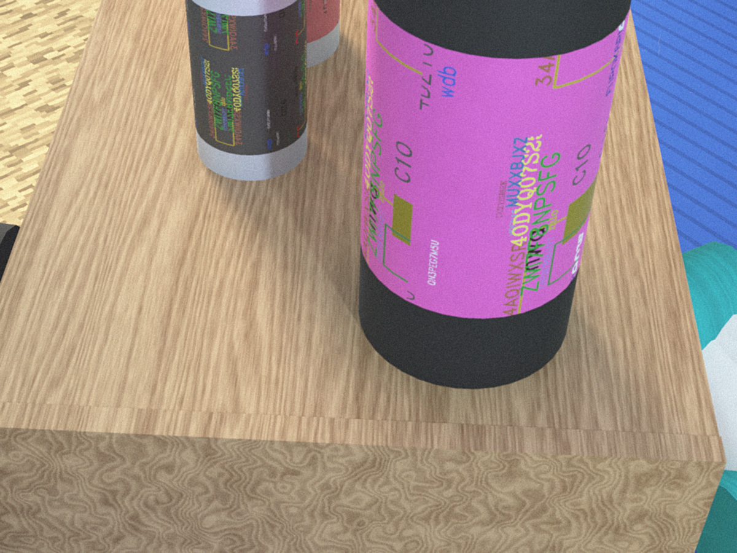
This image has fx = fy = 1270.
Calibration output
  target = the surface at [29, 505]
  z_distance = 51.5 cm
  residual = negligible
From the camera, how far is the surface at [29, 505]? The depth is 51.5 cm.
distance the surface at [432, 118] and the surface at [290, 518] Straight line: 18.5 cm.
